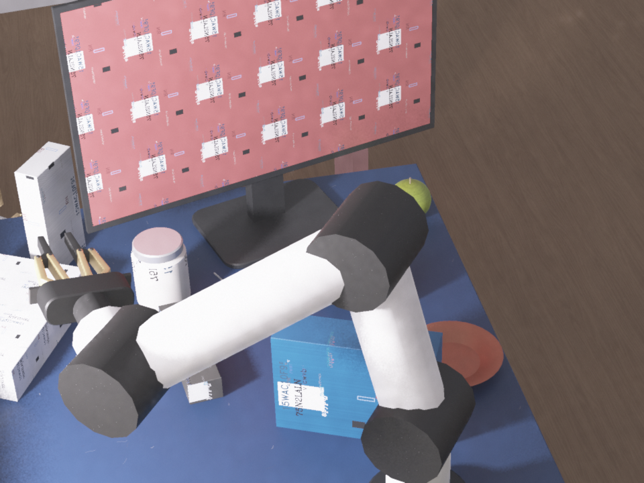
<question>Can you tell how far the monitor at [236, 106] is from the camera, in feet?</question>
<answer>It's about 6.9 feet away.</answer>
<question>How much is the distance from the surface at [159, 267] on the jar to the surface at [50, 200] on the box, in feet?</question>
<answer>I'd say 0.7 feet.</answer>
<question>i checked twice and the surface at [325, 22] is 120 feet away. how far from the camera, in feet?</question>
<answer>Roughly 6.9 feet. The 120 feet figure must have the wrong number or unit.</answer>
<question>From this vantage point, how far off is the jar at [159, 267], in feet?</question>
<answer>Maybe 6.6 feet.</answer>
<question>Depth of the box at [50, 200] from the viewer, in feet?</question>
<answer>I'd say 6.9 feet.</answer>
